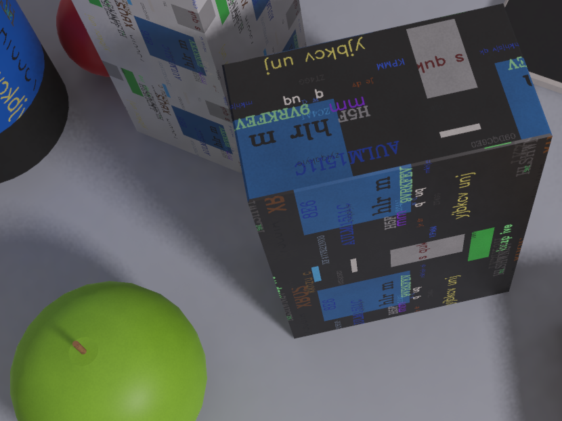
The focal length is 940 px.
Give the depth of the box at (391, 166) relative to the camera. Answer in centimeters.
32
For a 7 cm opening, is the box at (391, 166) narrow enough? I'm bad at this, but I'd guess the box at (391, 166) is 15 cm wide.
no
